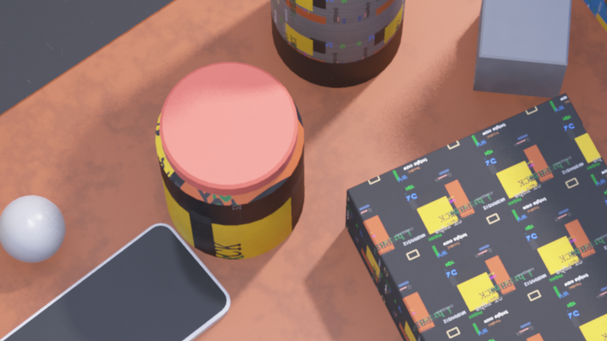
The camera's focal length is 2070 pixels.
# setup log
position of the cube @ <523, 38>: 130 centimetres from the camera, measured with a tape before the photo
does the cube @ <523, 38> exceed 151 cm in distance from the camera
No
